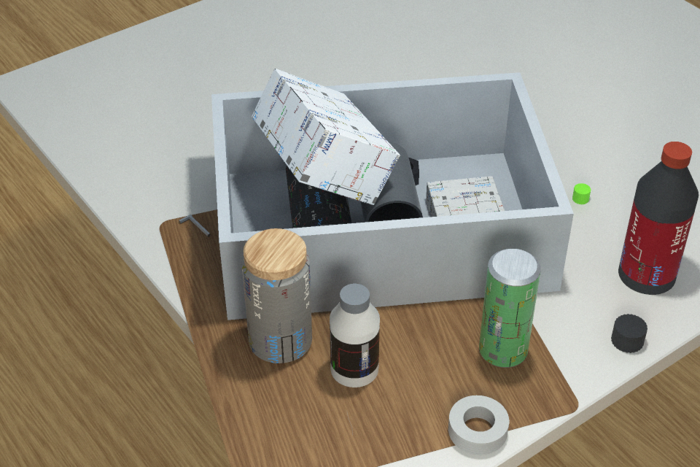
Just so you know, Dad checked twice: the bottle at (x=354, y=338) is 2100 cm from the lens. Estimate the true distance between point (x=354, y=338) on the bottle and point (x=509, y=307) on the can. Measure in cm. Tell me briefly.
Straight line: 16 cm.

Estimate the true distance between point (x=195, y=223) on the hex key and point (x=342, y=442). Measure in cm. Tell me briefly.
~36.8 cm

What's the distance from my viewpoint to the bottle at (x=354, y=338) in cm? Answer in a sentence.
That 2100 cm doesn't fit this picture. I'd estimate 118 cm.

